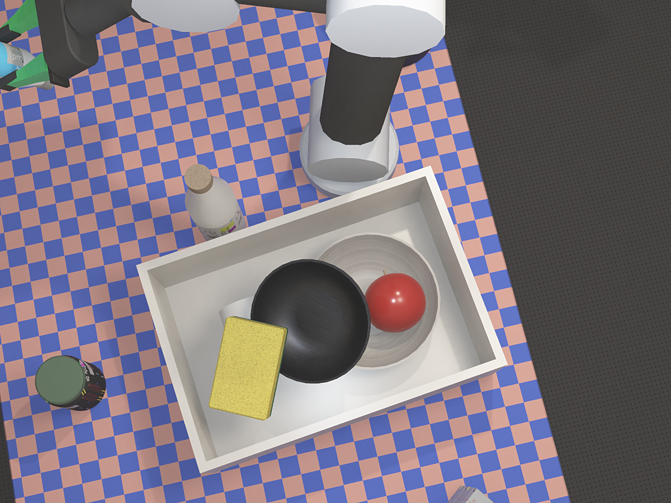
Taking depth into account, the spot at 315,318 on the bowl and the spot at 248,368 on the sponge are 10.5 centimeters apart.
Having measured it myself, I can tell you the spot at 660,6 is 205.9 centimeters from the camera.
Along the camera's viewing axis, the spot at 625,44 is 204 centimeters out.
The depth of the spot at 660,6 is 205.9 centimeters.
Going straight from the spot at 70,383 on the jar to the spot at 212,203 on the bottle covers 27.5 centimeters.
